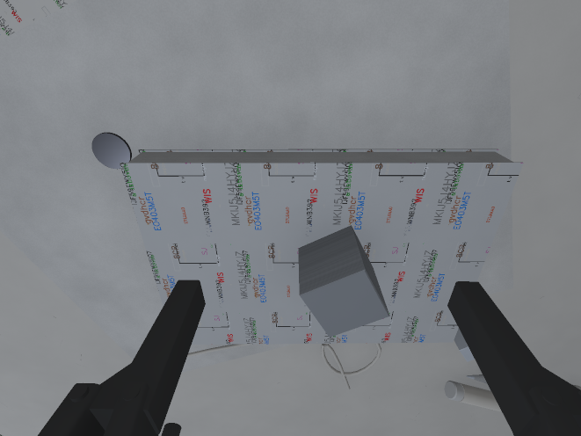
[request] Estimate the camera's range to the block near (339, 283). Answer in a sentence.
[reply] Its depth is about 0.163 metres.
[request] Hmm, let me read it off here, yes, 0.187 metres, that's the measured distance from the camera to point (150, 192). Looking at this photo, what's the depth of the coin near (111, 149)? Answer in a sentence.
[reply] It's 0.198 metres away.
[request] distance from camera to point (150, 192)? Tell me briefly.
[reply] 0.187 metres, going by the figure you gave.
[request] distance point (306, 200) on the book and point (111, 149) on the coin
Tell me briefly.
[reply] Straight line: 0.129 metres.
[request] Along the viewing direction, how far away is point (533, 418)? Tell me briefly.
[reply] 0.082 metres.
